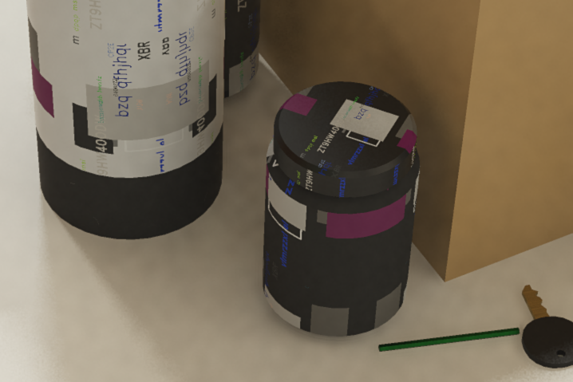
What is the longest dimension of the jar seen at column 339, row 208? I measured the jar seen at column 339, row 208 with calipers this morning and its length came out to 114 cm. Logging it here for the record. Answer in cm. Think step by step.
114 cm can't be right, so I'll go by the picture.
Depth ≈ 86.8 cm
Edge pixels: (337, 336), (345, 81)
Apparent size = √((345 − 337)² + (336 − 81)²) = 255 px
Focal length ≈ 1990 px
Real size = depth × apparent size ÷ focal length = 86.8 × 255 ÷ 1990 = 11.1 cm
